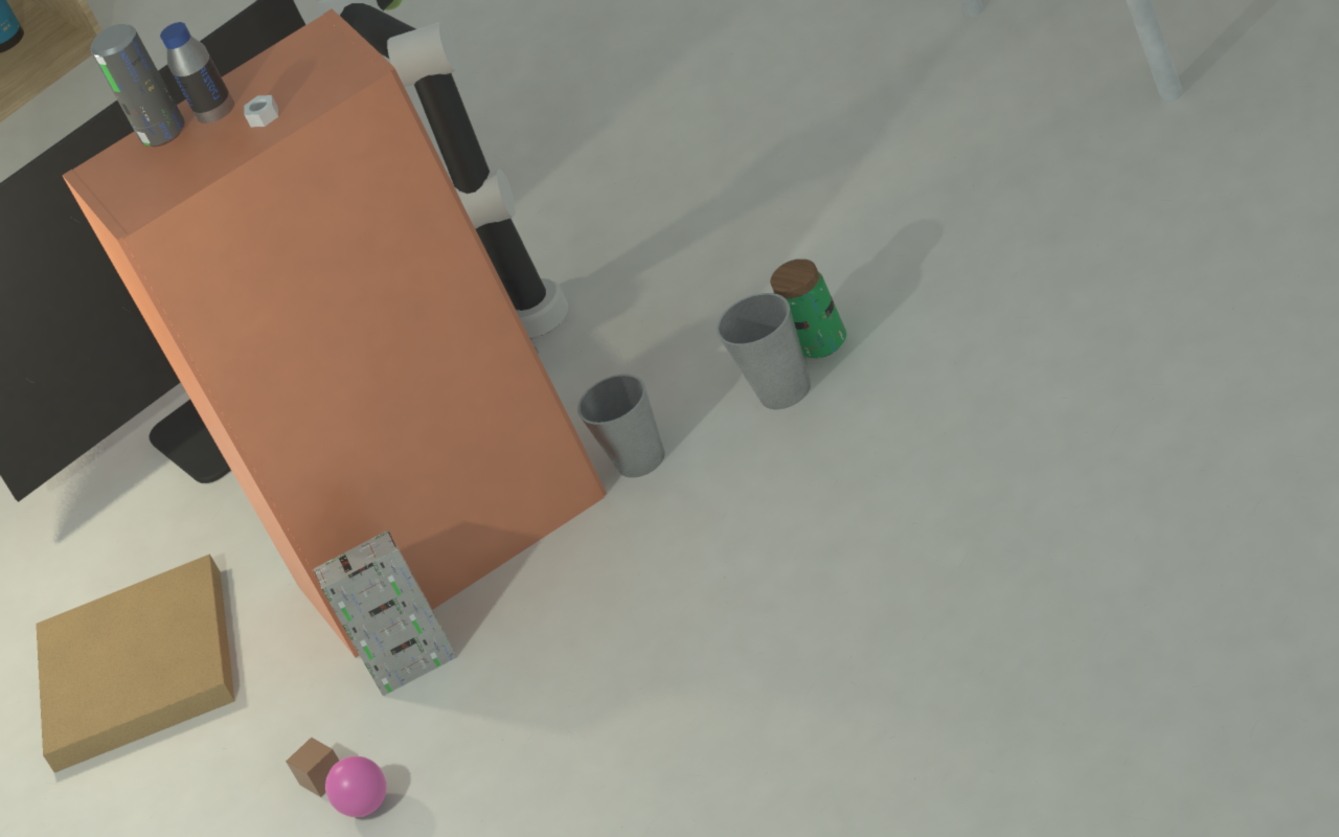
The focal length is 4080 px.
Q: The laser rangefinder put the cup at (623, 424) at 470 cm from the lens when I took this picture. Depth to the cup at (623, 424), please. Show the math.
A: Distance ≈ 470.0 cm (given)
So the depth is 470.0 cm.
